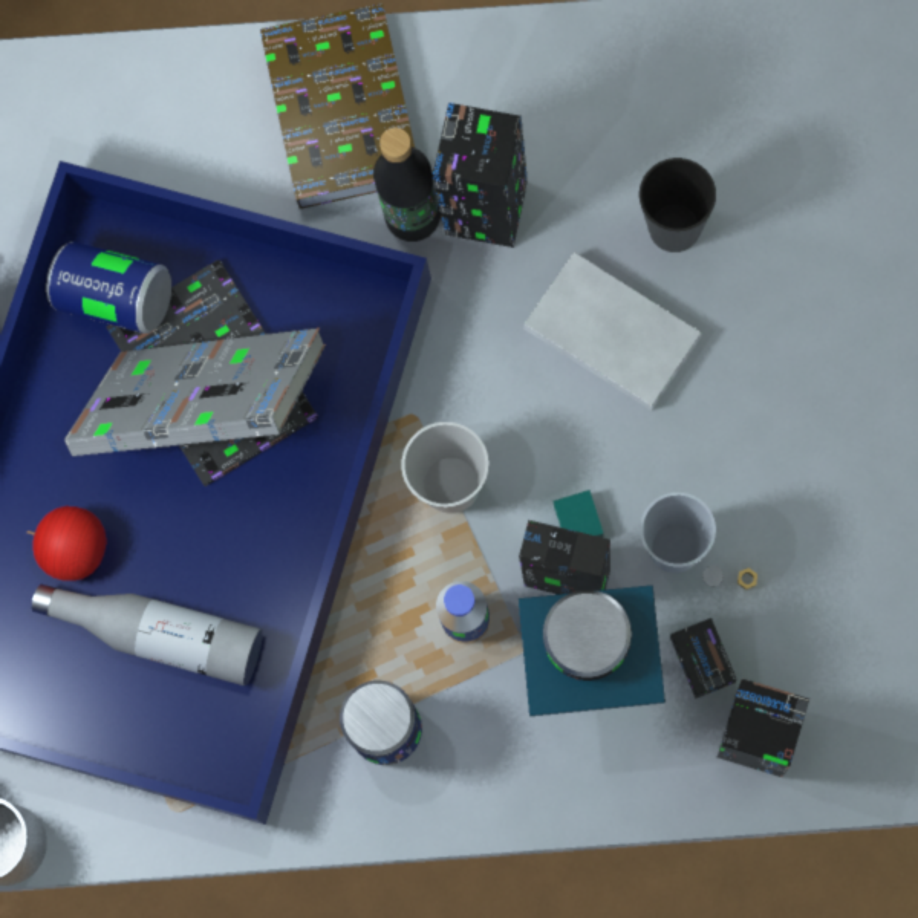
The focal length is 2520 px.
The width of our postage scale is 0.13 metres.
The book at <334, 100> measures 0.13 metres across.
